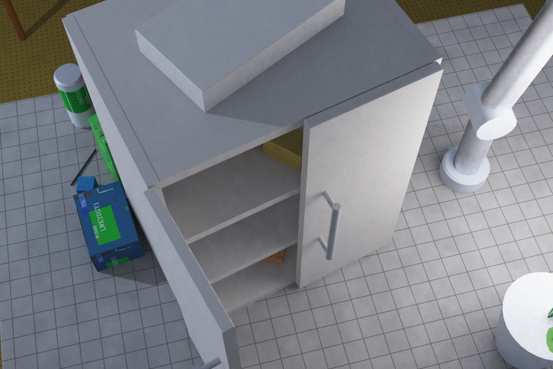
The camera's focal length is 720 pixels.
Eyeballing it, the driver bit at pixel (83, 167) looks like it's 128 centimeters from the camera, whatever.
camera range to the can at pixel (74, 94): 127 centimeters
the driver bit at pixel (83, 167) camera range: 132 centimeters
